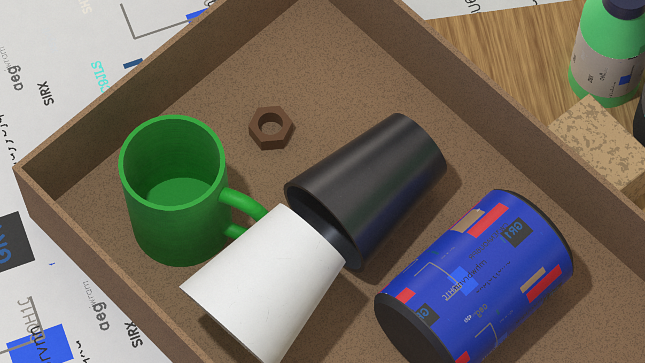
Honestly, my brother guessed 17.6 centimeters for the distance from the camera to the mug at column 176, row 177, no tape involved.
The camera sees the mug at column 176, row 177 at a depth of 120.1 centimeters.
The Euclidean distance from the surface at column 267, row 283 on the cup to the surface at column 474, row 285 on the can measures 12.6 centimeters.
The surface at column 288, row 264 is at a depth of 107.5 centimeters.
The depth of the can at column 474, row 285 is 109.3 centimeters.
